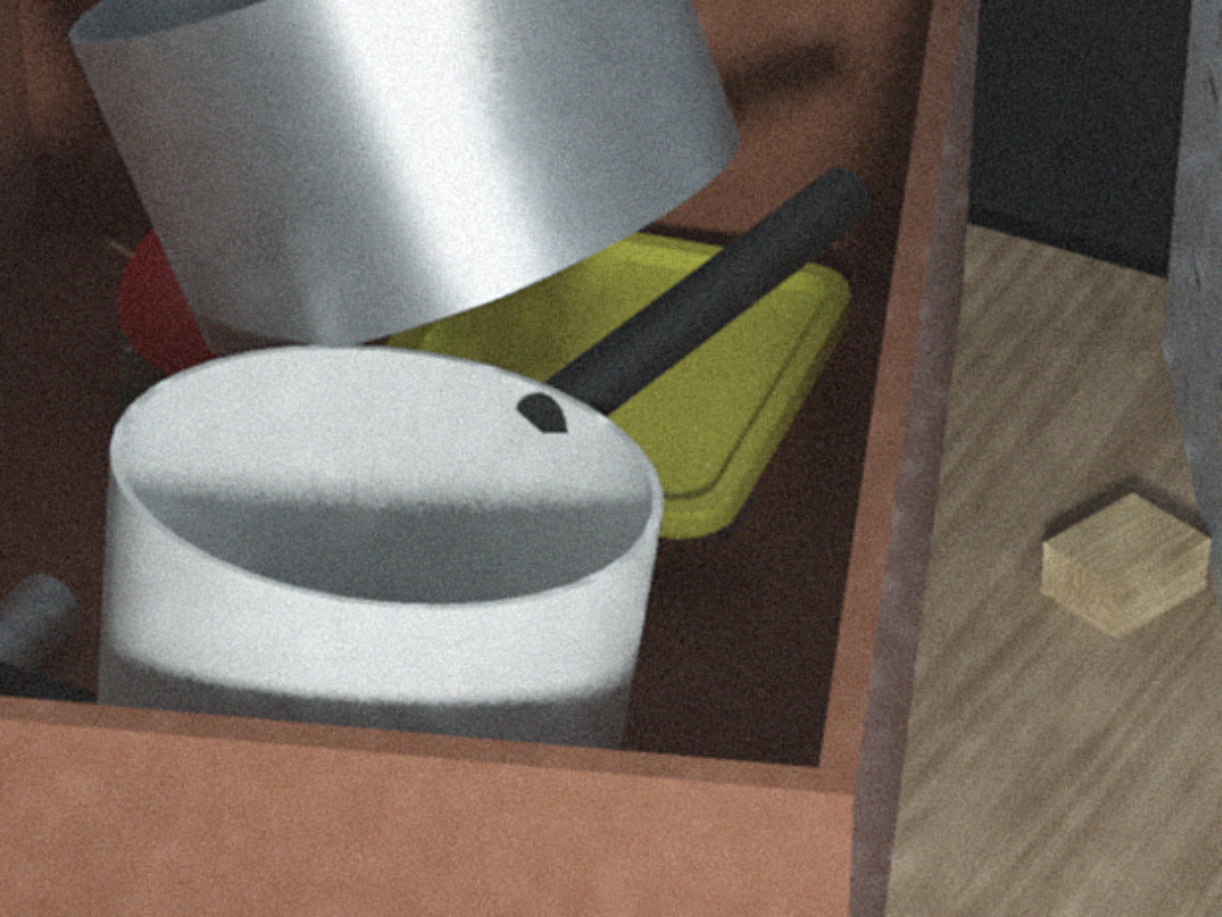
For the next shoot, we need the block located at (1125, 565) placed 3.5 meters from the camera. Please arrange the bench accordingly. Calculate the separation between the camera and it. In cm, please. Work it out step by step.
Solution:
Real size ≈ 5.7 cm
Opposite edges: (1059, 603), (1192, 527)
Apparent size = √((1192 − 1059)² + (603 − 527)²) = 153 px
Focal length ≈ 4440 px
Depth = focal length × real size / apparent size = 4440 × 5.7 / 153 = 165.4 cm
